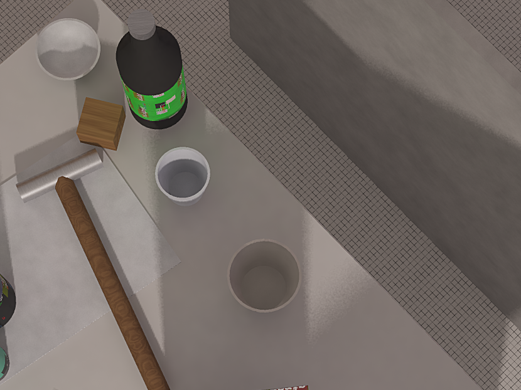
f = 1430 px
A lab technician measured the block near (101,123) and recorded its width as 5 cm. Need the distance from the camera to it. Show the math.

Physical size = 5.0 cm (your figure)
Opposite edges: (80, 118), (122, 129)
Size in pixels = √((122 - 80)² + (129 - 118)²) = 43 px
Depth = focal length × physical size / size in pixels = 1430 × 5.0 / 43 = 166.3 cm
